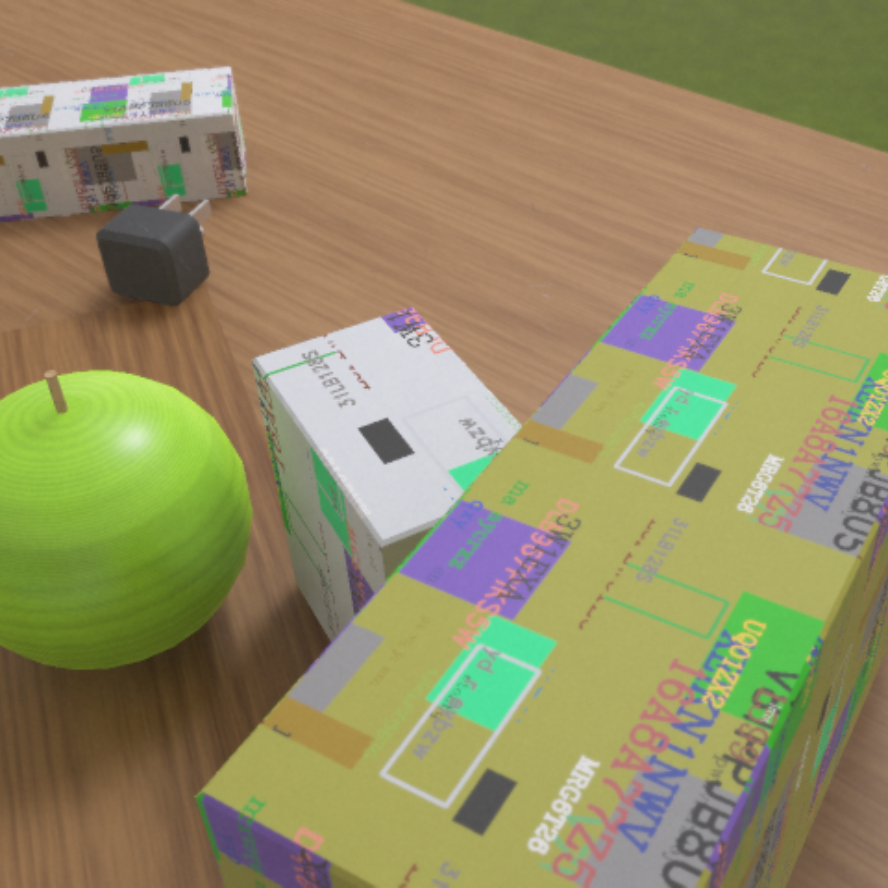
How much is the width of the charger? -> About 0.035 m
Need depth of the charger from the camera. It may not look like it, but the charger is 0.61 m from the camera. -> 0.61 m
